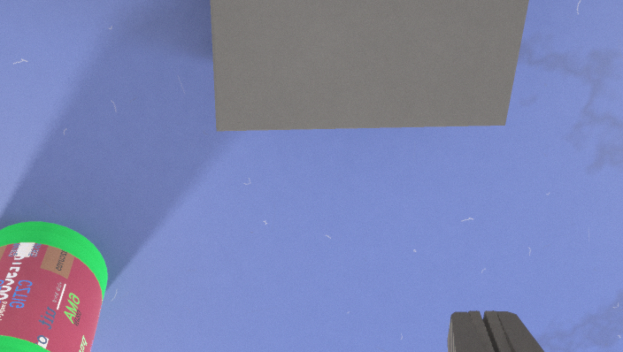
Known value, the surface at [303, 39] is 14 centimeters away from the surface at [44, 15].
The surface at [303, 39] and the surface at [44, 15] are 14 centimeters apart.
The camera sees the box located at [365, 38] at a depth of 27.4 centimeters.
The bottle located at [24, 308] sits 33.4 centimeters from the camera.
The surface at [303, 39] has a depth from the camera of 27.2 centimeters.
